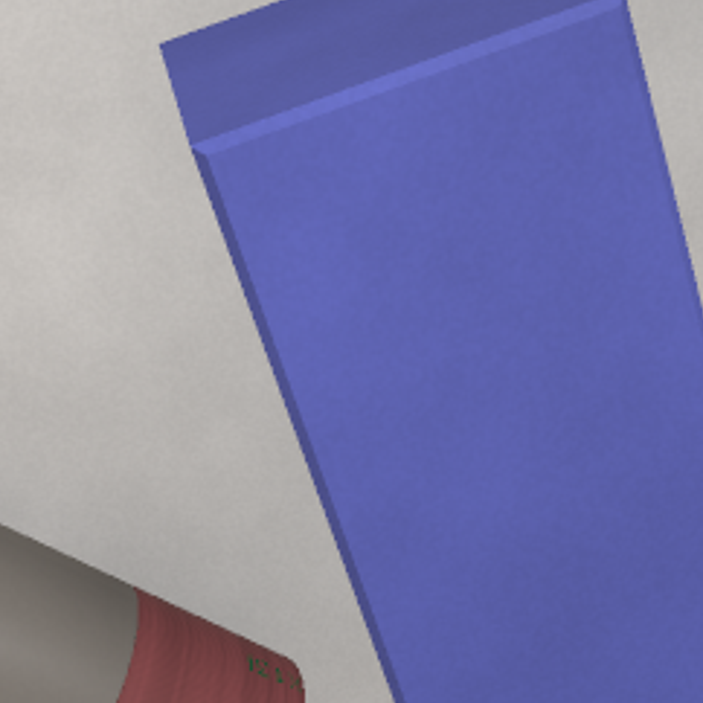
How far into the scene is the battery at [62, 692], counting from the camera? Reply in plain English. The battery at [62, 692] sits 18.3 cm from the camera.
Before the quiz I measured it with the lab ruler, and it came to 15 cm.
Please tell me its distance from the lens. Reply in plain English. The camera is separated from the battery at [62, 692] by 15 cm.
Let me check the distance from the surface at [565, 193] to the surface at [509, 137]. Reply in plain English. Taking depth into account, the surface at [565, 193] and the surface at [509, 137] are 0.7 cm apart.
